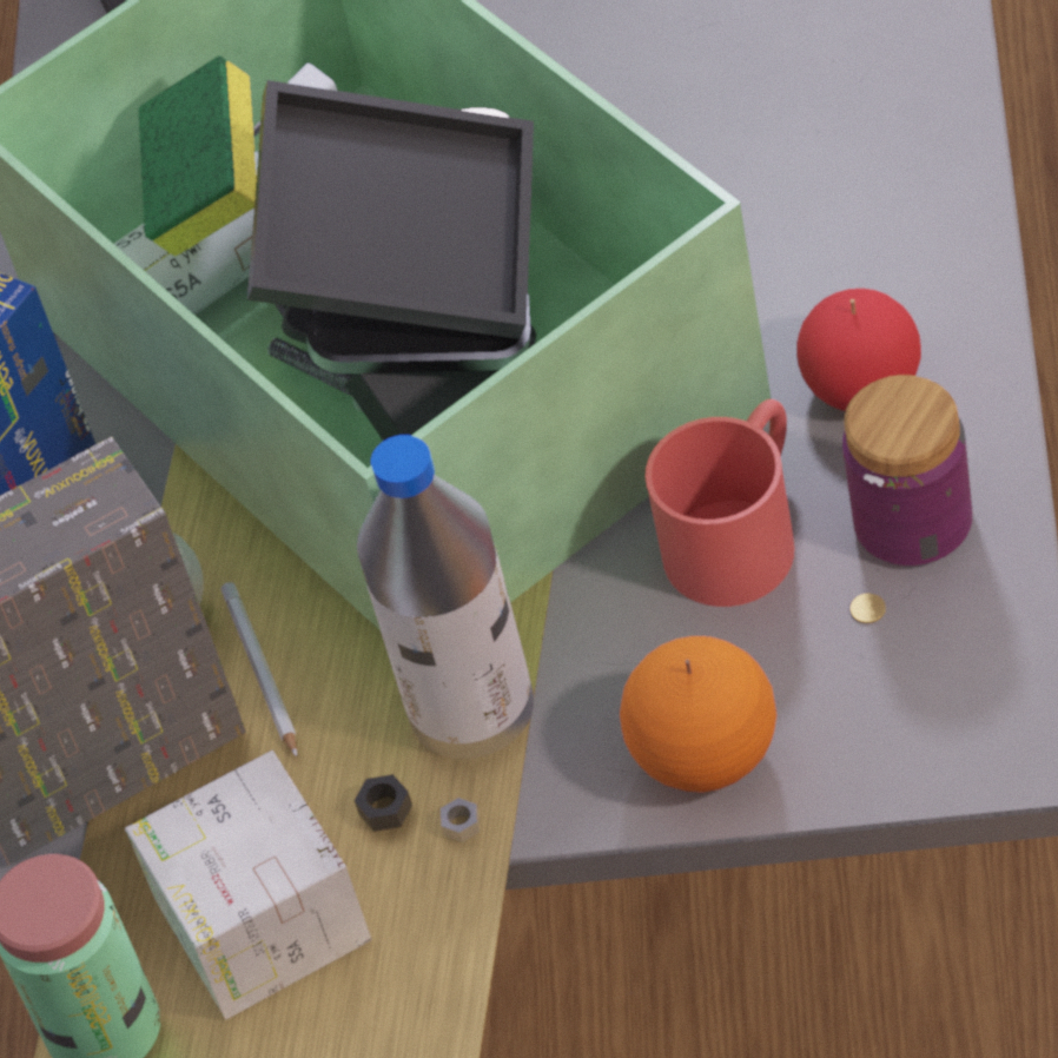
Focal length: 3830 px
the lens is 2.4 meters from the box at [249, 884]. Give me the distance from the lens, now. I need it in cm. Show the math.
Depth = 240.0 cm (your figure)
There's nothing to calculate: the depth is 240.0 cm.
